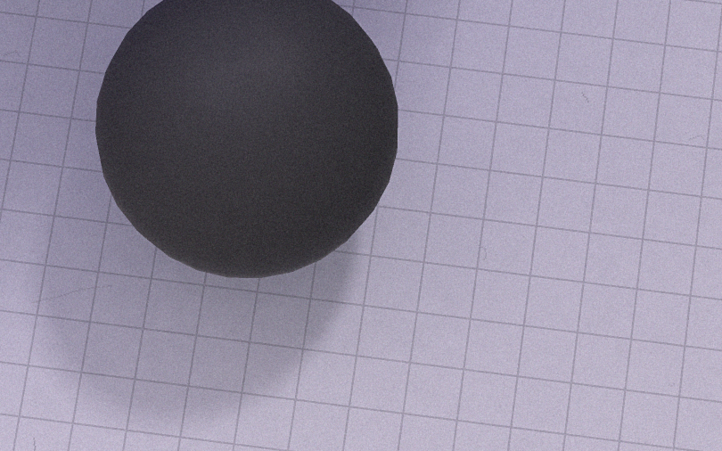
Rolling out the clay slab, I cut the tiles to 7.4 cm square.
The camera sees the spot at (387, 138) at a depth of 86 cm.
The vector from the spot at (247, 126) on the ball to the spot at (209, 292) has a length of 6.7 cm.
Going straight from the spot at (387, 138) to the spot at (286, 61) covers 3.2 cm.
